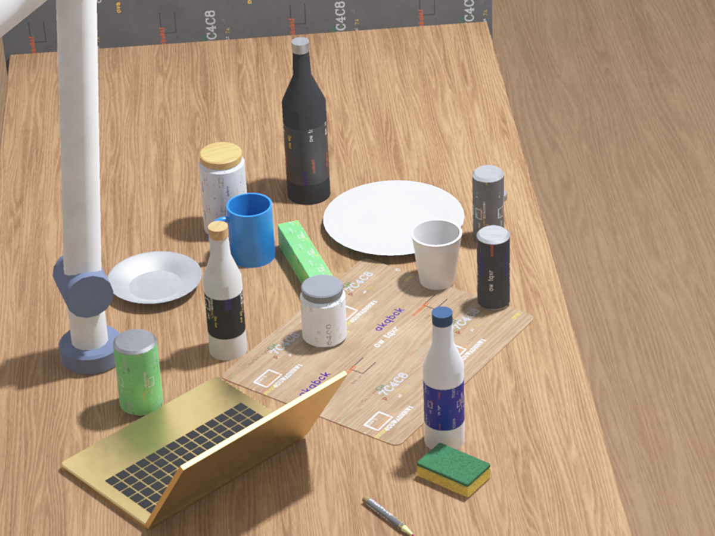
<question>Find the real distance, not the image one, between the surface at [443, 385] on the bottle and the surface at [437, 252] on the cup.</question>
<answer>0.42 m</answer>
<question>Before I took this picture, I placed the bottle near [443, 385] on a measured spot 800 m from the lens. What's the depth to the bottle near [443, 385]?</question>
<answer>That 800 m doesn't fit this picture. I'd estimate 3.26 m.</answer>
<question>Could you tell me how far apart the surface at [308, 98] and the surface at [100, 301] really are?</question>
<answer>0.58 m</answer>
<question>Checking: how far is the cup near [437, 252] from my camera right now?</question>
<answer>3.63 m</answer>
